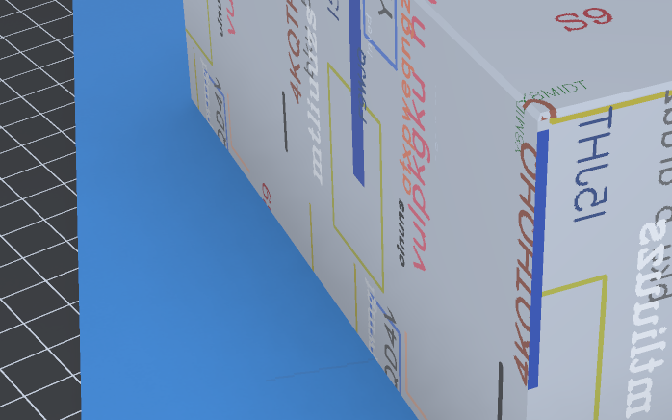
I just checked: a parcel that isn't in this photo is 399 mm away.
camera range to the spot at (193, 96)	418 mm
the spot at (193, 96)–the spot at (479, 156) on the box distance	163 mm
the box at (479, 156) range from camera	265 mm
